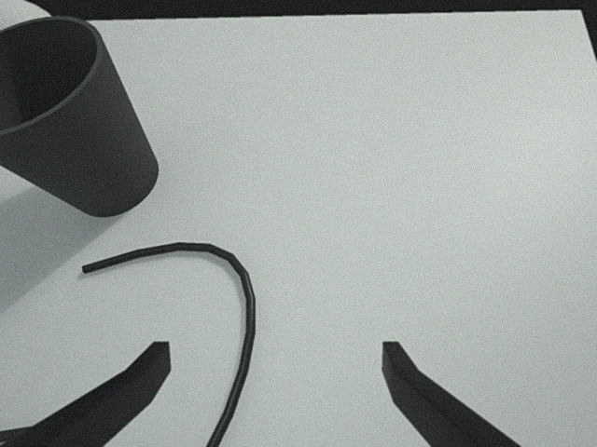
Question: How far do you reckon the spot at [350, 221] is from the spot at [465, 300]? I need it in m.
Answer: 0.075

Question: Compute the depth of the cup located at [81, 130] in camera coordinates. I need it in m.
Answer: 0.184

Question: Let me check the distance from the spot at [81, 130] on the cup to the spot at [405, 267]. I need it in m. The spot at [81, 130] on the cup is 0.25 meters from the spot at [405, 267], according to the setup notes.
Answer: 0.25

